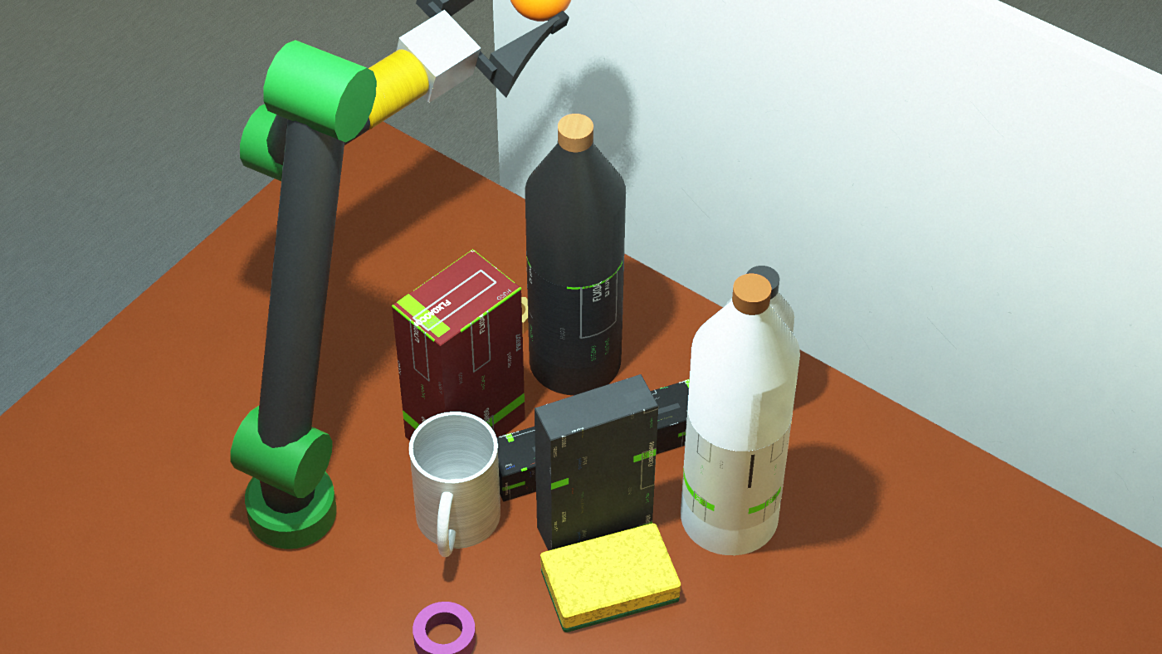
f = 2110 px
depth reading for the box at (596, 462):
1.78 meters.
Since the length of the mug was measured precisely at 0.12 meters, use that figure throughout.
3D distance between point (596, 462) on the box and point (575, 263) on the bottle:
0.18 meters.
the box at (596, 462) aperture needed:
0.1 meters.
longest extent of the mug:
0.12 meters.
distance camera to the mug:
1.8 meters.
